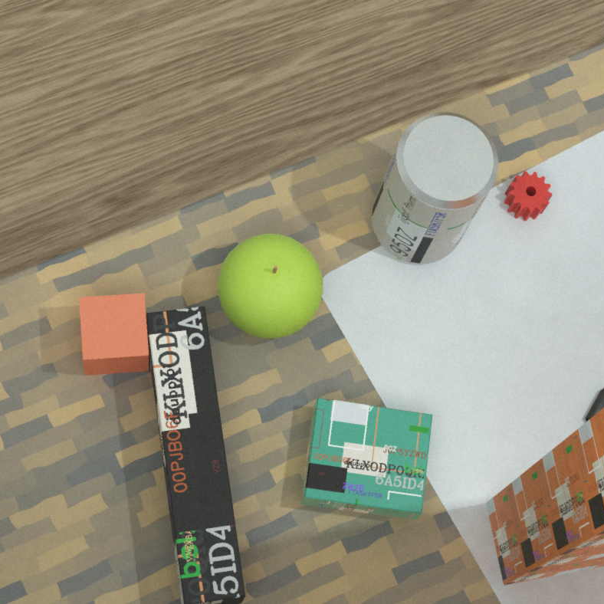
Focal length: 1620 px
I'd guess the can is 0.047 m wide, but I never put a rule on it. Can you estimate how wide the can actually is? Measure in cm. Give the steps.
Distance ~ 102.9 cm
Opposite edges: (389, 166), (478, 210)
Apparent size = sqrt((478 - 389)**2 + (210 - 166)**2) = 99 px
True size = distance * apparent size / focal length = 102.9 * 99 / 1620 = 6.3 cm
